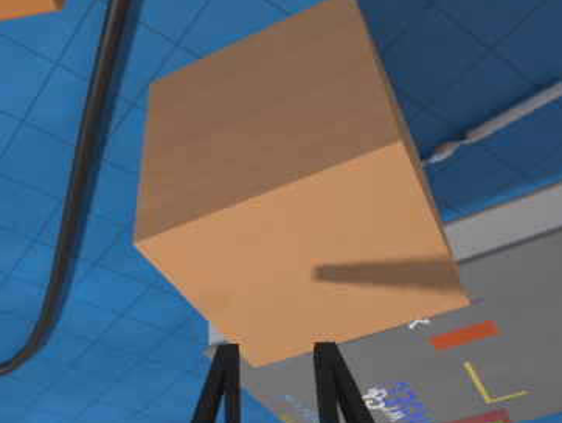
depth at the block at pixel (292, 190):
121 mm
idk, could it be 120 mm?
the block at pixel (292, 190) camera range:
121 mm
